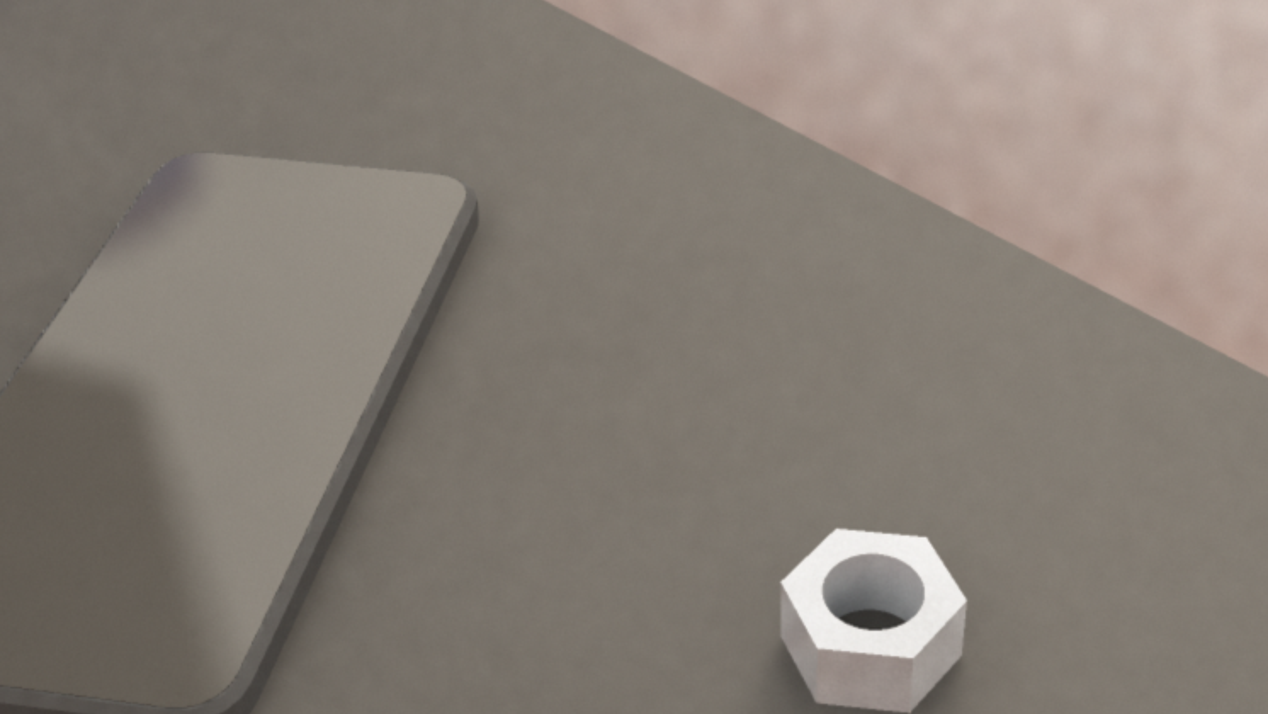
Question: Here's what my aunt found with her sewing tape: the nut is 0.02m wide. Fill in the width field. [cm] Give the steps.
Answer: Actual size = 2.0 cm (your figure)
So the width is 2.0 cm.
